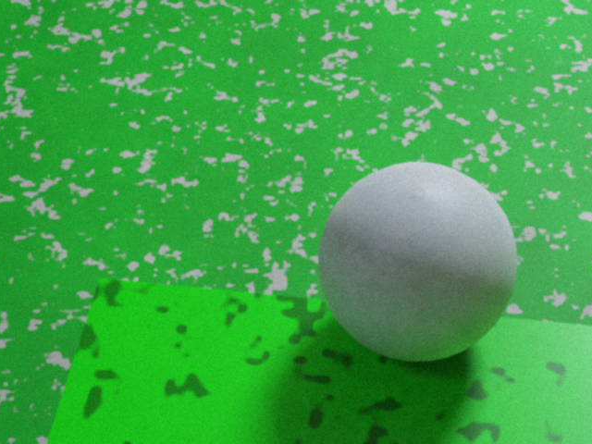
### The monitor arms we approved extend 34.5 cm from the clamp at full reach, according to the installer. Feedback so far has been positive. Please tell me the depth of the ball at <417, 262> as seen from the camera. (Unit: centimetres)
32.7 cm

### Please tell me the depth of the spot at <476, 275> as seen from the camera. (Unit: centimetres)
33 cm

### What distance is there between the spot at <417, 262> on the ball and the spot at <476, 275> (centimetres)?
1.4 cm

